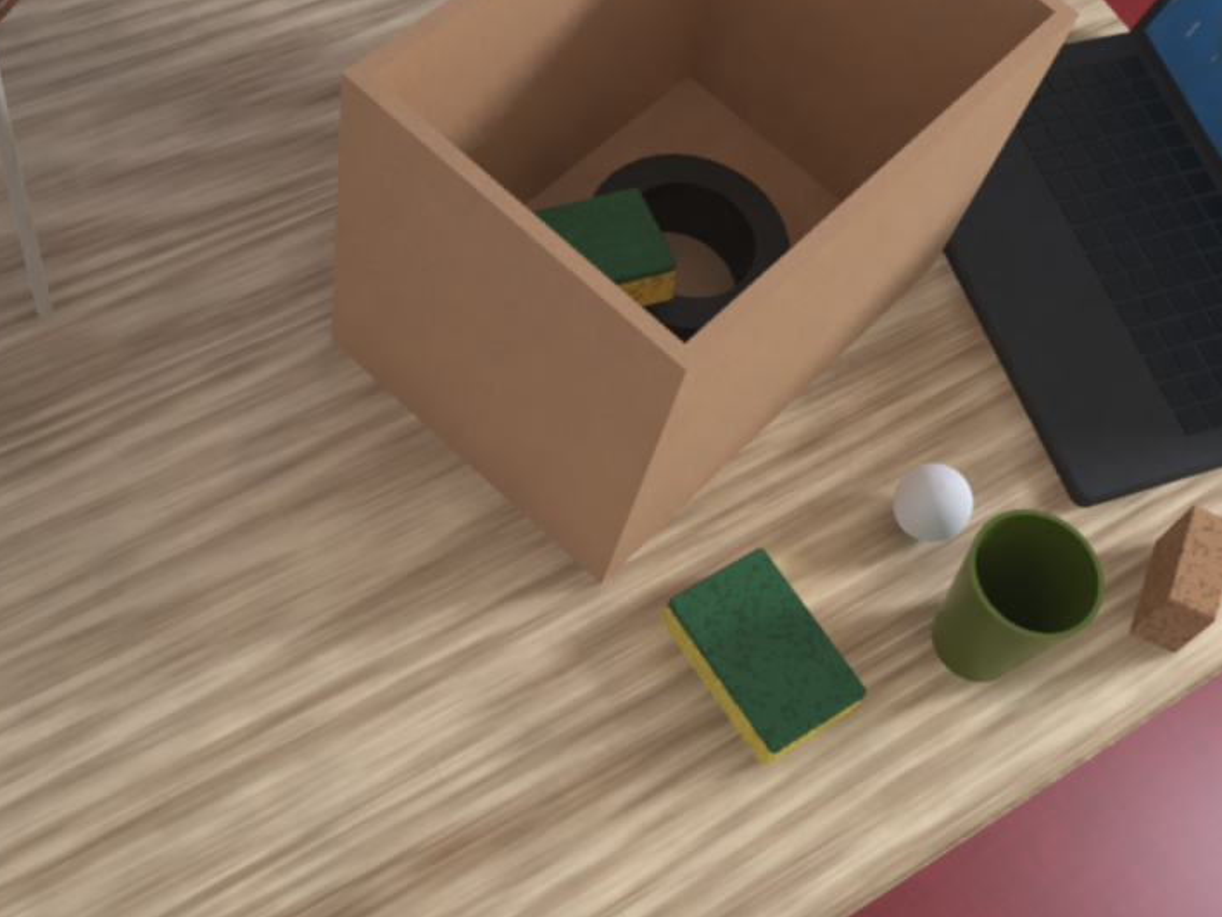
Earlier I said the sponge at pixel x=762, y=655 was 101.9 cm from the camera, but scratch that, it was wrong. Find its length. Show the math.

Depth ~ 86.8 cm
Endpoints: (709, 577), (817, 732)
Size in pixels = sqrt((817 - 709)**2 + (732 - 577)**2) = 189 px
Focal length ~ 1720 px
True size = depth * size in pixels / focal length = 86.8 * 189 / 1720 = 9.5 cm
